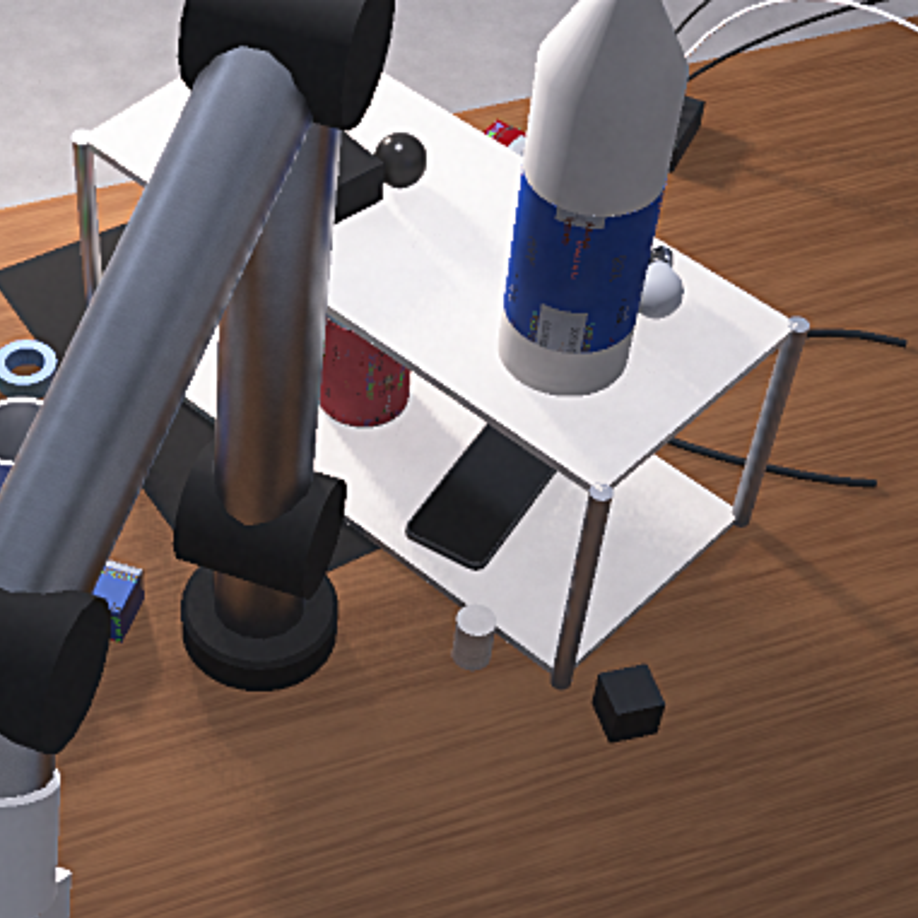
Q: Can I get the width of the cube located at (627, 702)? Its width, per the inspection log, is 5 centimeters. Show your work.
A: Physical size = 5.0 cm (from the question)
So the width is 5.0 cm.
